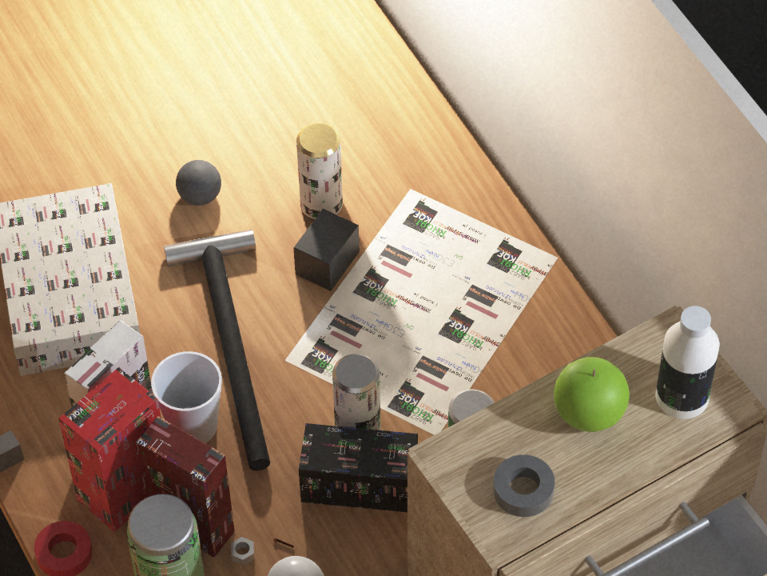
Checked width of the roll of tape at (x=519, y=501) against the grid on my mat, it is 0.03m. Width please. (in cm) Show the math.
Real size ≈ 3.0 cm (as stated)
So the width is 3.0 cm.
